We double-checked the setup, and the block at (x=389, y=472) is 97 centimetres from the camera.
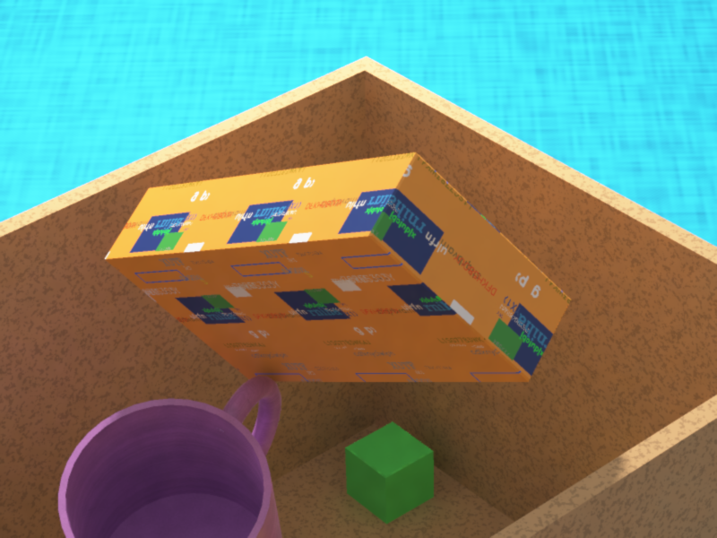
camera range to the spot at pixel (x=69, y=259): 87 centimetres.
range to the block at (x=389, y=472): 97 centimetres.
